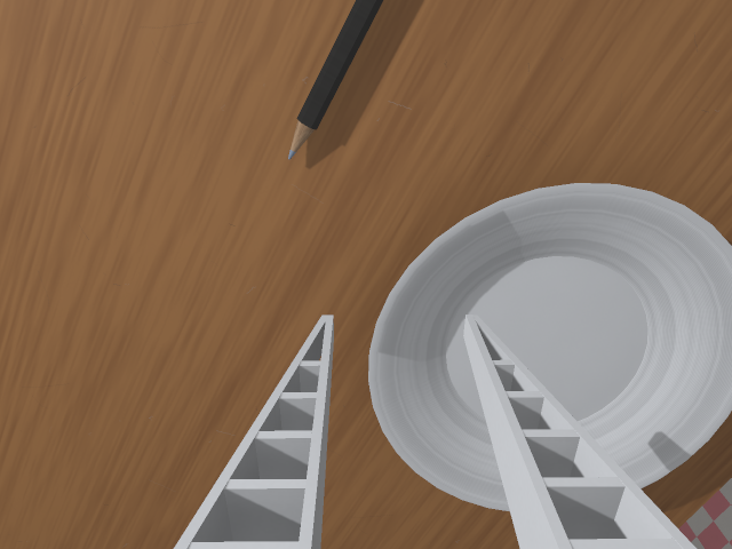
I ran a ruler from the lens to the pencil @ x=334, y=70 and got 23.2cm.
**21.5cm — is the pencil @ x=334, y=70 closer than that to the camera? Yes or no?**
No

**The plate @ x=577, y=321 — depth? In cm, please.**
About 28.5cm

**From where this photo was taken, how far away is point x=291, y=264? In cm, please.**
About 27.8cm

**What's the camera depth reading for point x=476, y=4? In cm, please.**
About 23cm

